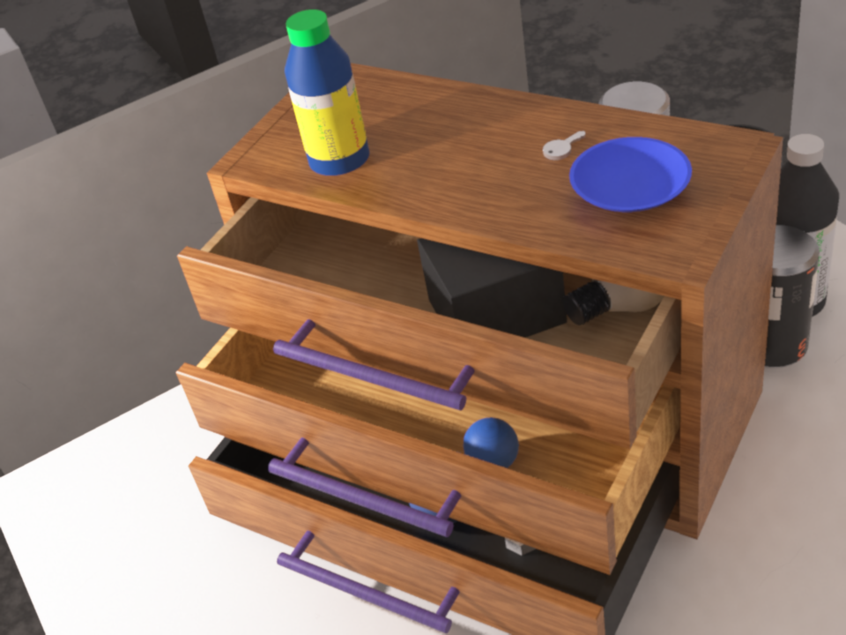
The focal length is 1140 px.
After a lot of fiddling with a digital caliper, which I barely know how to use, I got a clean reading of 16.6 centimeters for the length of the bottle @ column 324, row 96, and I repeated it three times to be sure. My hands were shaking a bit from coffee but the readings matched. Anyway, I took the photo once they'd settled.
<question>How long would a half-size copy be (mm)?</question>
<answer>83 mm</answer>
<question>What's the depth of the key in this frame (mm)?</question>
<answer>~1136 mm</answer>
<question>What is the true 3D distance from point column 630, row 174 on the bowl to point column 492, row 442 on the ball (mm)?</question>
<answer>~288 mm</answer>
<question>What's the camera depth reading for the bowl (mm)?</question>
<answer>~1087 mm</answer>
